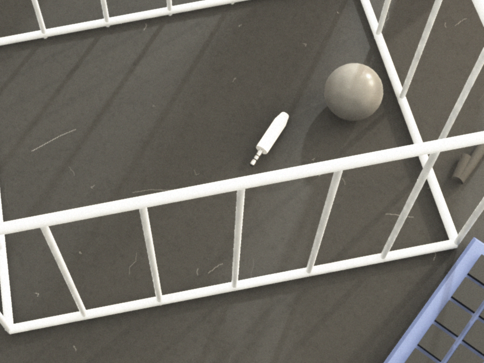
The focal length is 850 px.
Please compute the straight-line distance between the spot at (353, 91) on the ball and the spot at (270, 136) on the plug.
~6.4 centimetres.
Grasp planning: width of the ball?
~3.9 centimetres.
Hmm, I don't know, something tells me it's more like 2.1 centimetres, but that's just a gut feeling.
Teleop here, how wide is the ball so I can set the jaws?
~3.9 centimetres.
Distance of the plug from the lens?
~58.8 centimetres.
